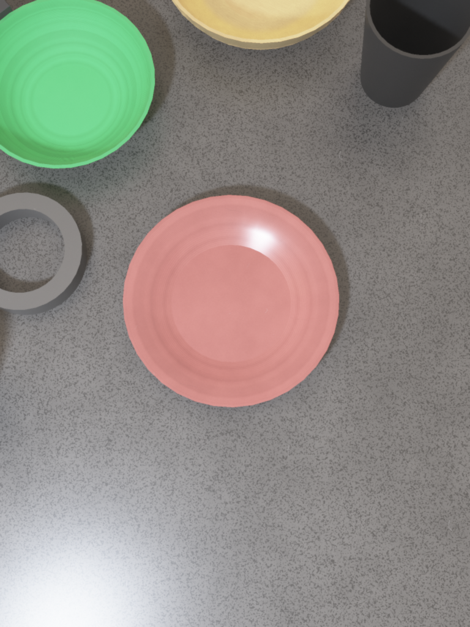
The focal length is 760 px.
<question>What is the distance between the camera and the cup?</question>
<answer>27.5 inches</answer>
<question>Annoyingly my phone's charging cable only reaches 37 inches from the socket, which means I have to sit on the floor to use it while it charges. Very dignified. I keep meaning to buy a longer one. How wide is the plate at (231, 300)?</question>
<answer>7.3 inches</answer>
